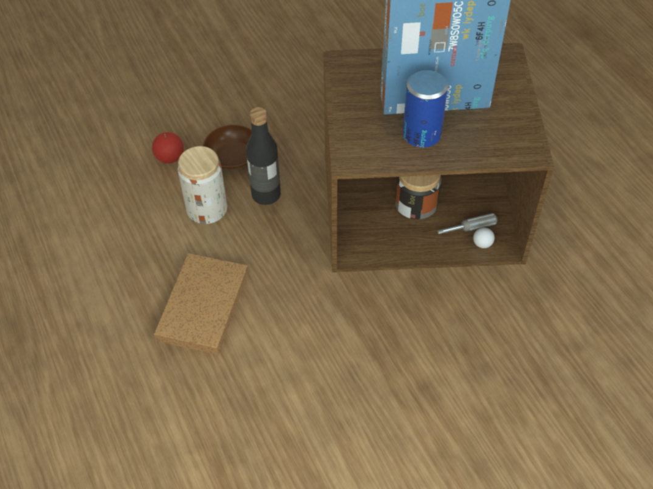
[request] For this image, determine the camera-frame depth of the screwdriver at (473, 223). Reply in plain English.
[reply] The distance from the camera to the screwdriver at (473, 223) is 1.75 meters.
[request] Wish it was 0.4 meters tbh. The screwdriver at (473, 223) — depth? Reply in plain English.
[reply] The distance from the camera to the screwdriver at (473, 223) is 1.75 meters.
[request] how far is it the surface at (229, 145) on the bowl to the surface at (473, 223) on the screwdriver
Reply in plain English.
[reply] As the crow flies, the surface at (229, 145) on the bowl to the surface at (473, 223) on the screwdriver is 0.54 meters.
